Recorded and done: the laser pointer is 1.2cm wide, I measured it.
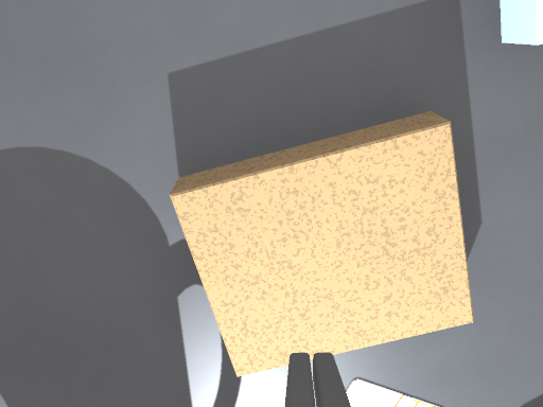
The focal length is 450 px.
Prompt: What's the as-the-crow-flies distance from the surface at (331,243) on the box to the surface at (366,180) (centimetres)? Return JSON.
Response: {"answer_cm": 3}

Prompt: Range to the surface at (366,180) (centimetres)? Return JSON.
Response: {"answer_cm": 17.7}

